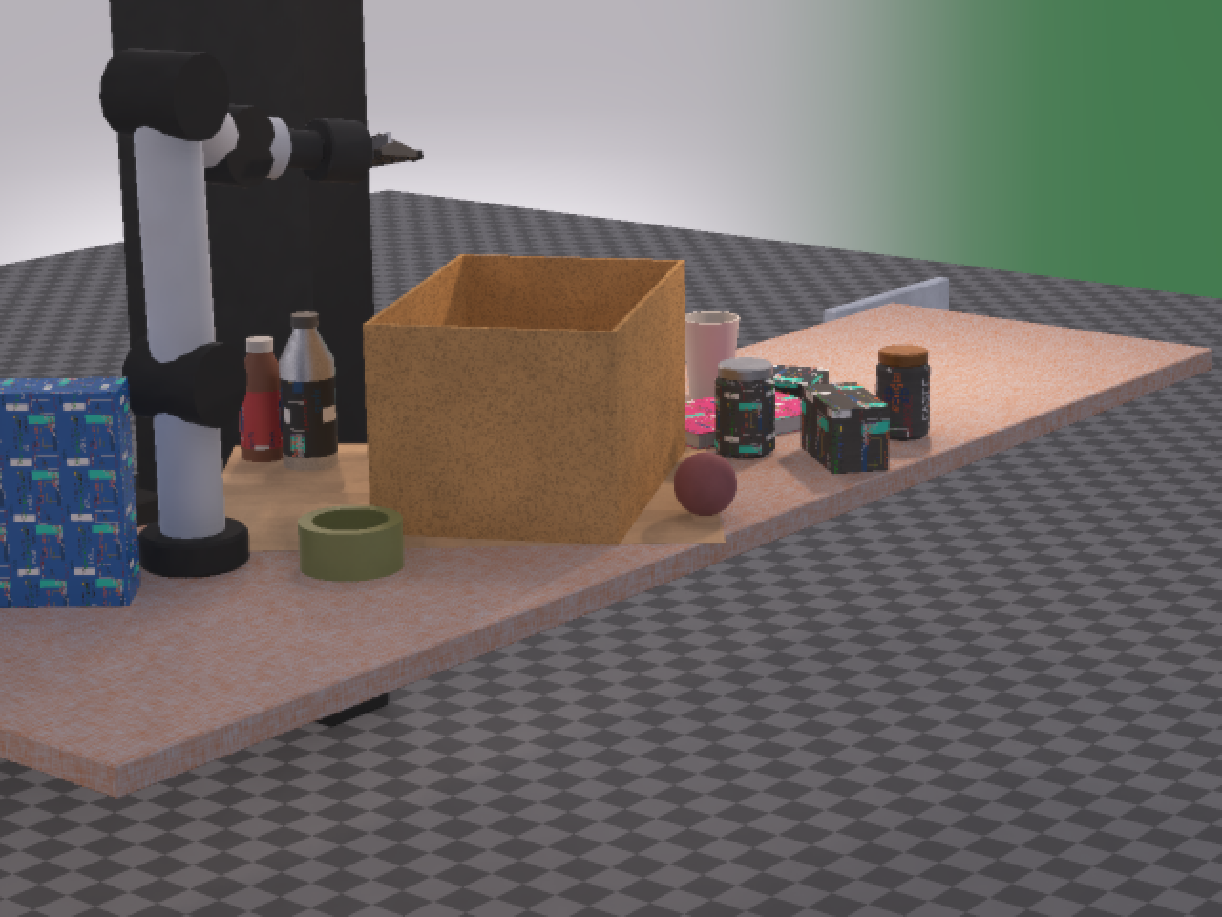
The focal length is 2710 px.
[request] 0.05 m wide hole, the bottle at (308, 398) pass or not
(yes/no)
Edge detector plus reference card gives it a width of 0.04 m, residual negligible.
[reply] yes
